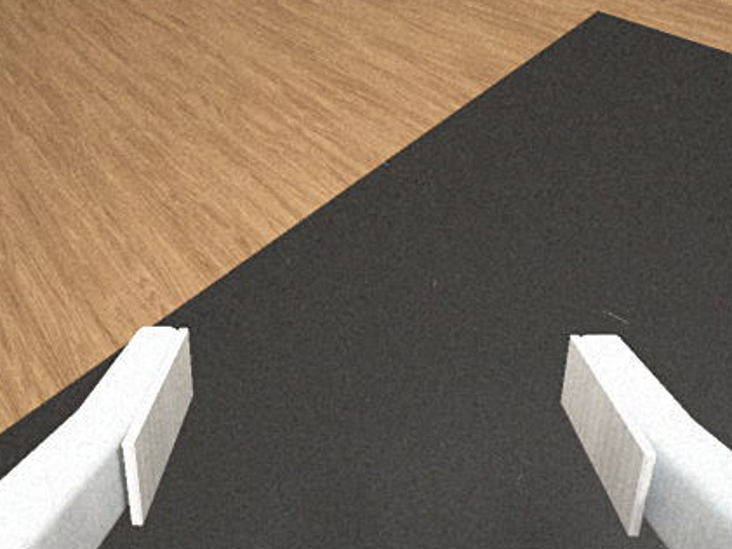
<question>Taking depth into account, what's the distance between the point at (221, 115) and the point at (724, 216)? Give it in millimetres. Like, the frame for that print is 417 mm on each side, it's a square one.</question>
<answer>1582 mm</answer>
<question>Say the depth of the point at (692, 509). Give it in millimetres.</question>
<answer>99 mm</answer>
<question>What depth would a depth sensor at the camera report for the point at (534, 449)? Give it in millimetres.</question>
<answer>373 mm</answer>
